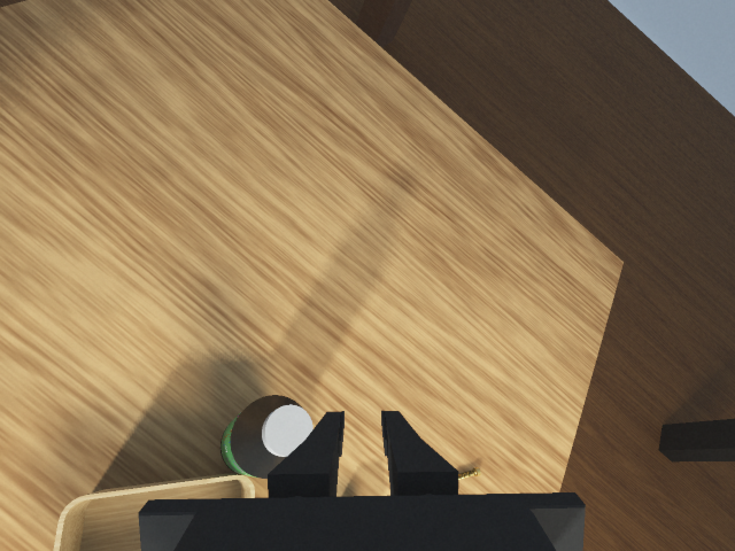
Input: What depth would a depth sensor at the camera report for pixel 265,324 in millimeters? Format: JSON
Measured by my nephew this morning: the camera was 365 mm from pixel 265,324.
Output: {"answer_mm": 365}
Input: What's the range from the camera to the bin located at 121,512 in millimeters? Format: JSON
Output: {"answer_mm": 272}
